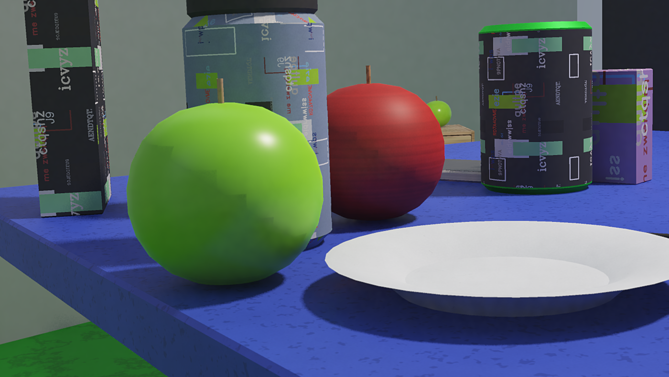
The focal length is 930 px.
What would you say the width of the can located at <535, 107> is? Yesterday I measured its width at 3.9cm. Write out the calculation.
True size ≈ 3.9 cm (as stated)
There's nothing to calculate: the width is 3.9 cm.
